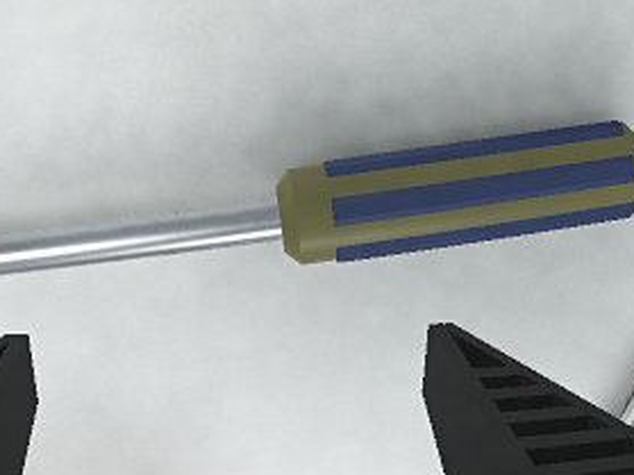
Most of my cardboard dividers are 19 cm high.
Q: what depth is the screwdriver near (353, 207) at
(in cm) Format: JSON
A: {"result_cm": 16.7}
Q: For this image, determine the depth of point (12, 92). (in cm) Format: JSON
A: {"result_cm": 17.1}
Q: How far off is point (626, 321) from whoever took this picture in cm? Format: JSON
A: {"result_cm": 21}
